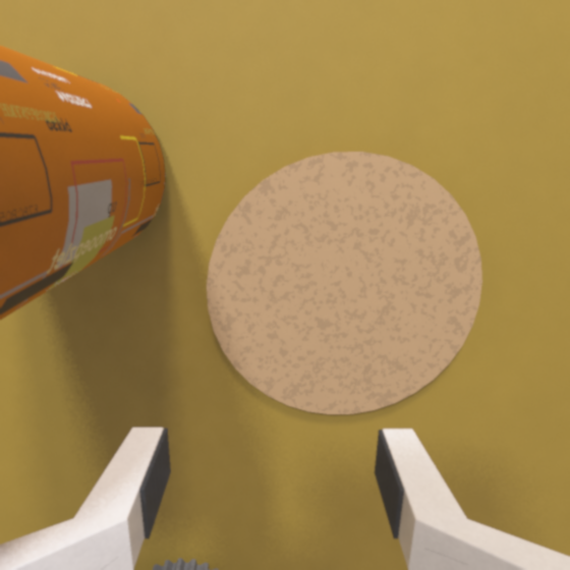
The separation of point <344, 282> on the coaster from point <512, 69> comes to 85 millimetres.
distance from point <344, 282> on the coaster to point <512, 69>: 85 millimetres
